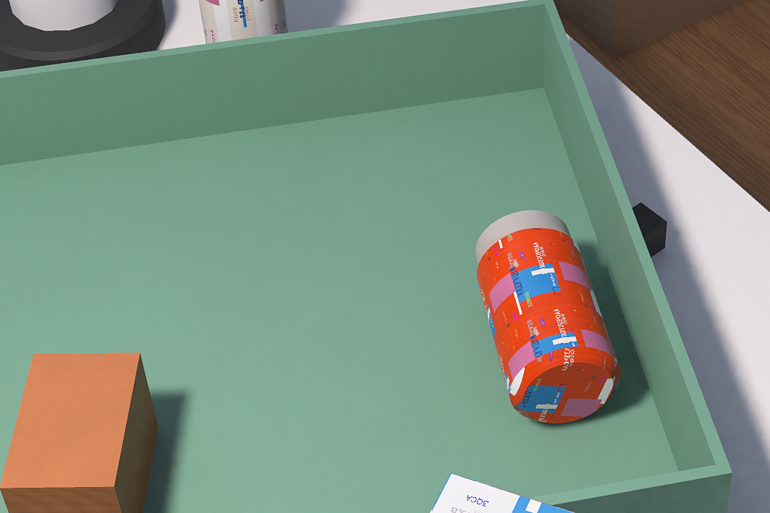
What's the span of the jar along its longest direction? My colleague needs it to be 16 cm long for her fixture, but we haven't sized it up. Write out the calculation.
Distance ~ 96.0 cm
Endpoints: (518, 212), (574, 419)
Apparent size = sqrt((574 - 518)**2 + (419 - 212)**2) = 214 px
Focal length ~ 1680 px
Physical size = distance * apparent size / focal length = 96.0 * 214 / 1680 = 12.2 cm
